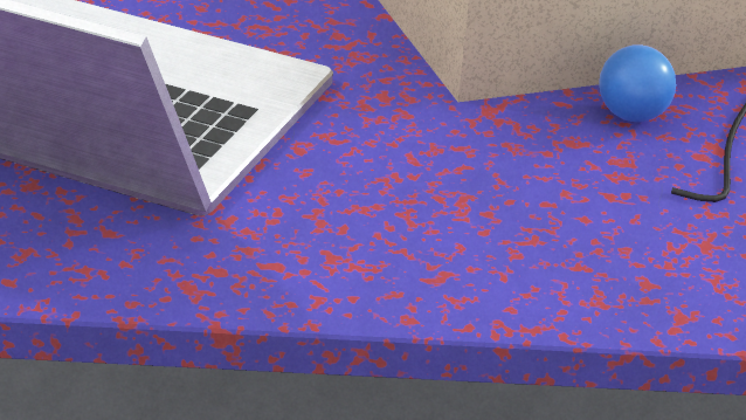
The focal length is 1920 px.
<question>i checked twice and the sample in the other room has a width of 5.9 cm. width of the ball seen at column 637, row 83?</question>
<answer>Approximately 5.5 cm</answer>
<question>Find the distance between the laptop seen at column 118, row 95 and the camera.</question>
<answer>Approximately 115.1 cm</answer>
